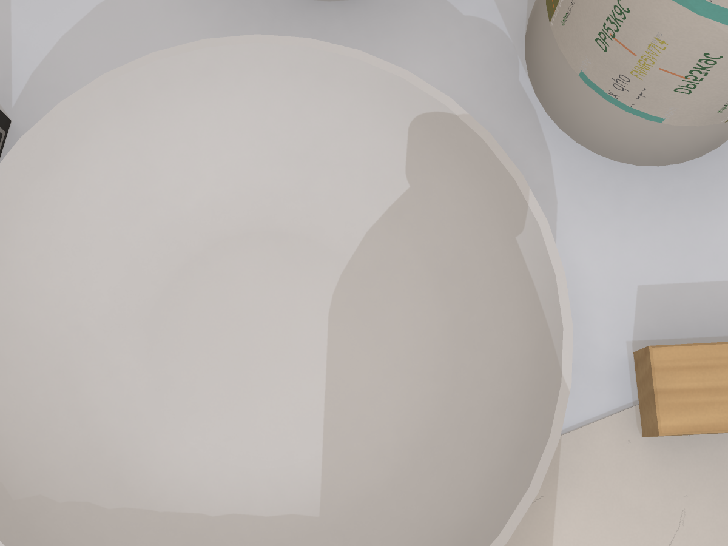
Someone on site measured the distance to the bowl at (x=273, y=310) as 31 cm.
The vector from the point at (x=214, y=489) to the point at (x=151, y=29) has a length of 16.5 cm.
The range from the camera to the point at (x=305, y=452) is 30 cm.
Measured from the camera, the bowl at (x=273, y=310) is 31 cm away.
